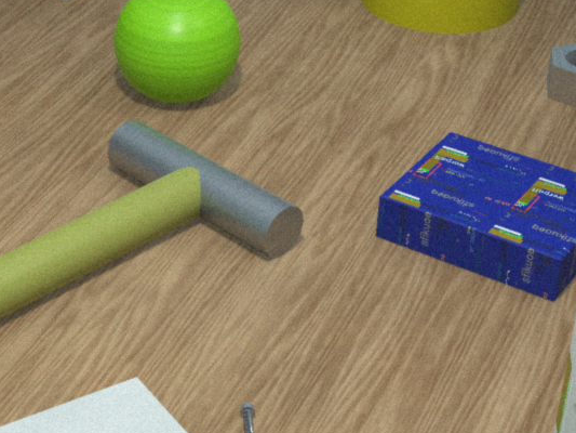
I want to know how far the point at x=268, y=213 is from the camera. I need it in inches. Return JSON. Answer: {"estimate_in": 28}
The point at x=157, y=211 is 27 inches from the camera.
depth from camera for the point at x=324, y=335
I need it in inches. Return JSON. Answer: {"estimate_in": 26}
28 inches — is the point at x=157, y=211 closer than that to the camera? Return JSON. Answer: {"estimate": true}
